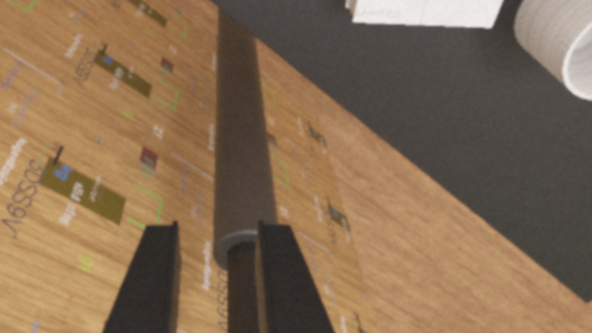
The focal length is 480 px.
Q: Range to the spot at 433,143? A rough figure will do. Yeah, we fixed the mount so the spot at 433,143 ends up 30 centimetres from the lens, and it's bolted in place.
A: 30 centimetres.
